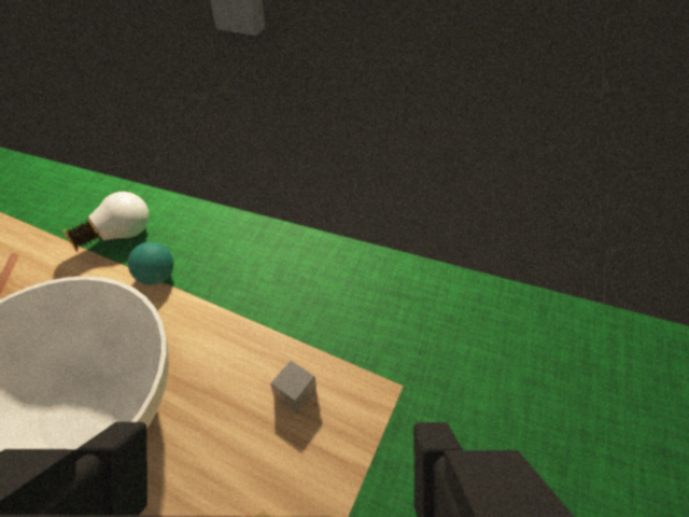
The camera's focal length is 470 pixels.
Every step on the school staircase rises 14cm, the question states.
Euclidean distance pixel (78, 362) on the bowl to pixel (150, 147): 186cm.
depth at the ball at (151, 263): 41cm.
